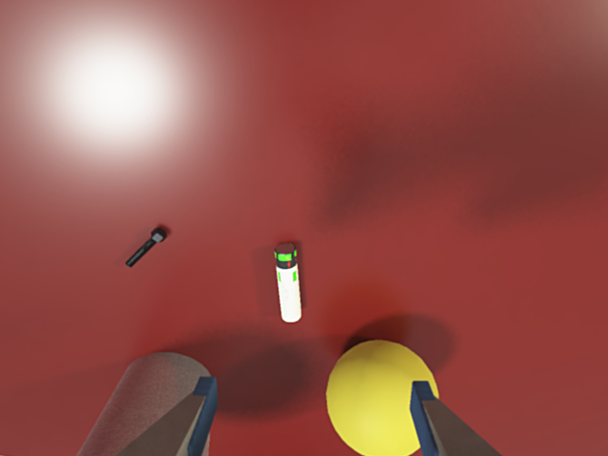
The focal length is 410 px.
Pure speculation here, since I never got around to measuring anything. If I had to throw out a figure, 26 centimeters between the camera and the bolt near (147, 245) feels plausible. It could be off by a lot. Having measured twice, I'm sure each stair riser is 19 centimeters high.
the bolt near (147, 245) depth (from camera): 20.1 centimeters
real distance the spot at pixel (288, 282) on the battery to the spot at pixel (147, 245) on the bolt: 7.1 centimeters
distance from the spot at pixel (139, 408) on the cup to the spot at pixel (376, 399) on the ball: 11.8 centimeters
